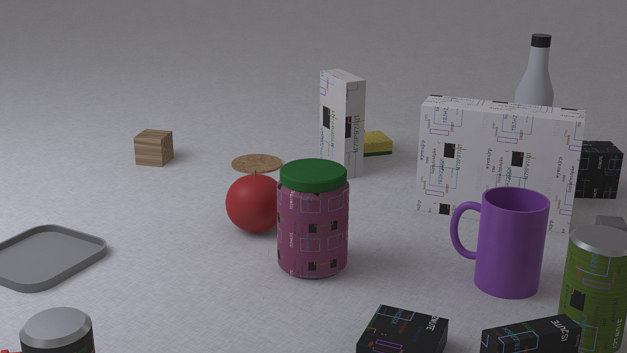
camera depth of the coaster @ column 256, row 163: 1248 millimeters
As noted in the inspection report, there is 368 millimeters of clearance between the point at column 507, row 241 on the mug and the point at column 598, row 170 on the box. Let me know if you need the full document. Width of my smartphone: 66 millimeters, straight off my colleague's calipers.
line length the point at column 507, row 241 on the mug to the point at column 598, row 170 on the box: 368 millimeters
